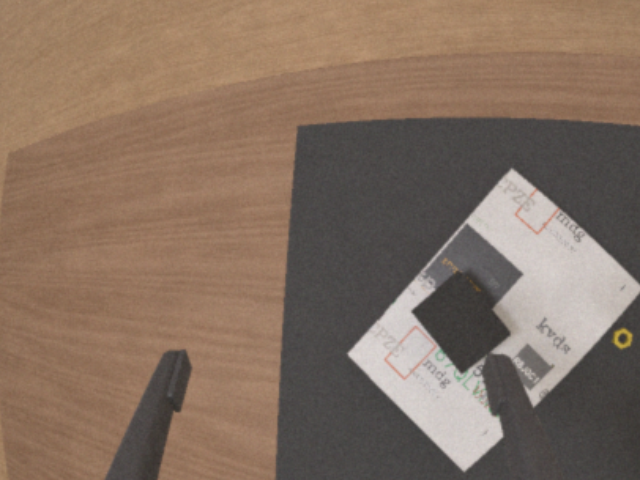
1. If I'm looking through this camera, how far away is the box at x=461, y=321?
It's 13.8 inches away.
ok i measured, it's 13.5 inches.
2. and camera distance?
The camera is 13.5 inches from the box at x=461, y=321.
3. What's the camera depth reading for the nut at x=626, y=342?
Depth: 13 inches.
